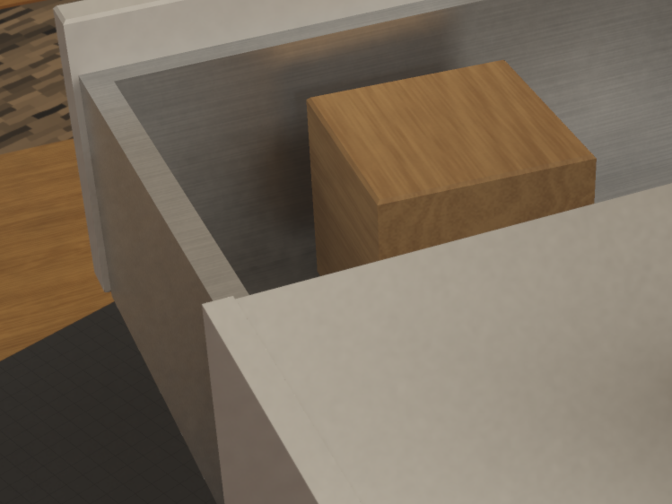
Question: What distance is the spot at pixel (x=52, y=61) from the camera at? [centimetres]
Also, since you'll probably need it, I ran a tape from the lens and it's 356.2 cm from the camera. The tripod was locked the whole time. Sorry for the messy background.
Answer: 356.2 cm.

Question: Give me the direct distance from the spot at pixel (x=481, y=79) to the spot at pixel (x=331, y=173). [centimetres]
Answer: Around 6.8 cm.

